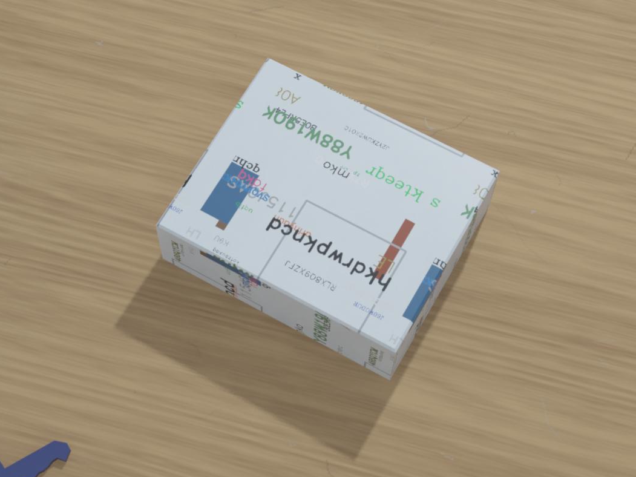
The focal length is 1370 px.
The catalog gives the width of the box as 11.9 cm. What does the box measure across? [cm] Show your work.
Actual size = 11.9 cm (from the question)
Answer: 11.9 cm
